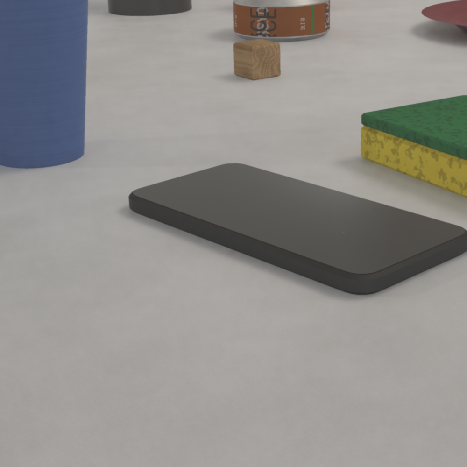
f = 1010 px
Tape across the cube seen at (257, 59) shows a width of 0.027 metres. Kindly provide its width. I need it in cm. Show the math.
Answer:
Real size ≈ 2.7 cm (given)
So the width is 2.7 cm.
